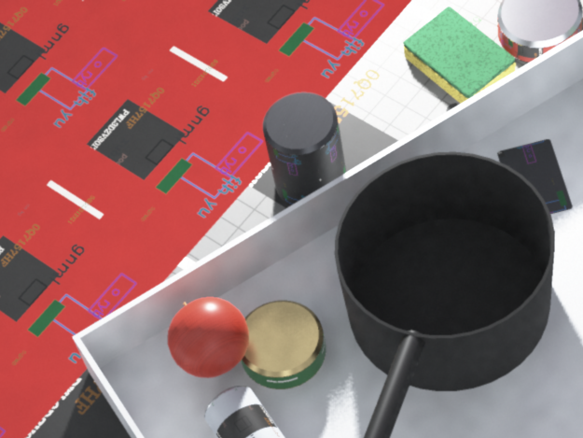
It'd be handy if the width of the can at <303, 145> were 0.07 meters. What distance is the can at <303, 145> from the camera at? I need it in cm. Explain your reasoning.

Real size ≈ 7.2 cm
Edges: (269, 154), (341, 138)
Size in the image = √((341 − 269)² + (154 − 138)²) = 74 px
Focal length ≈ 1800 px
Depth = focal length × real size / size in the image = 1800 × 7.2 / 74 = 175.1 cm
